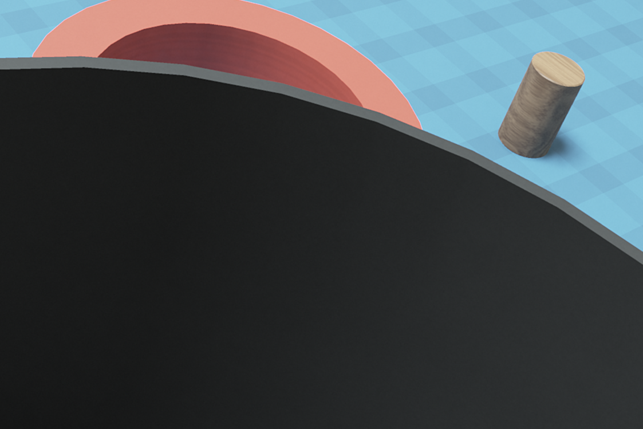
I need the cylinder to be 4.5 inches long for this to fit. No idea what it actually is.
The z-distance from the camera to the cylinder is 15.6 inches.
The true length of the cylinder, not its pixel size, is 1.4 inches.
